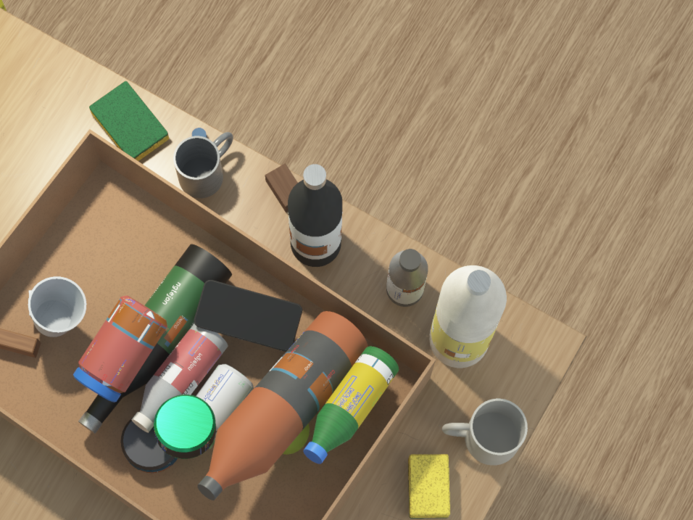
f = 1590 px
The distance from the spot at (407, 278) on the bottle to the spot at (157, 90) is 4 ft.
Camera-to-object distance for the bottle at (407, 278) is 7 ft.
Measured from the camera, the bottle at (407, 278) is 7 ft away.
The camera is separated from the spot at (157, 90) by 10 ft.
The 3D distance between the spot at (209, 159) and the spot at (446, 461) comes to 2 ft.
